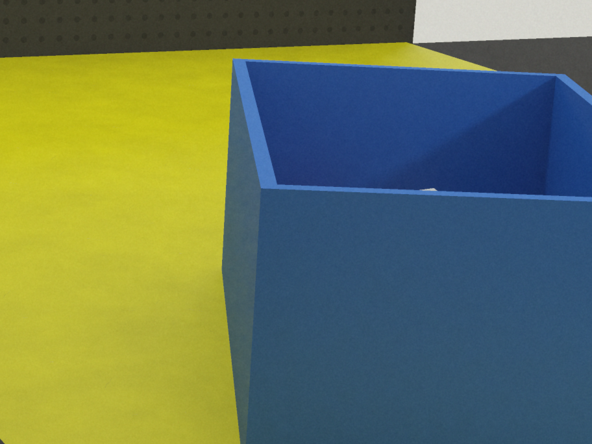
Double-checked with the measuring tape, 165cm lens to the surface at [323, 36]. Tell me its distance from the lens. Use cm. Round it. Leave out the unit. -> 165
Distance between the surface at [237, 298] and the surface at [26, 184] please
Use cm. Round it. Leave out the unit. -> 36
